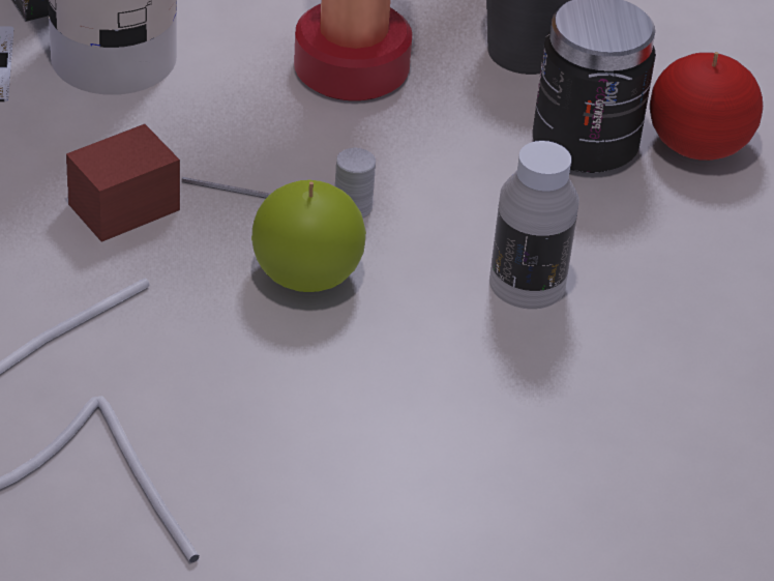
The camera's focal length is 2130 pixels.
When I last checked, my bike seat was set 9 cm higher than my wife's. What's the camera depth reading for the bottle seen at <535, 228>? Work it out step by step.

Real span ≈ 4.6 cm
Endpoints: (497, 219), (575, 230)
Apparent span = √((575 − 497)² + (230 − 219)²) = 79 px
Depth = focal length × real span / apparent span = 2130 × 4.6 / 79 = 124.0 cm
